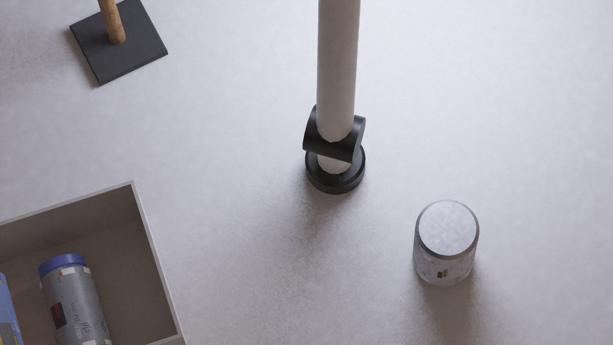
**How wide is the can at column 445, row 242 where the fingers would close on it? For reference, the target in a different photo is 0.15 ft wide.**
About 0.2 ft.

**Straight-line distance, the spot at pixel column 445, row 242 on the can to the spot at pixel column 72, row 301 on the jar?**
About 1.4 ft.

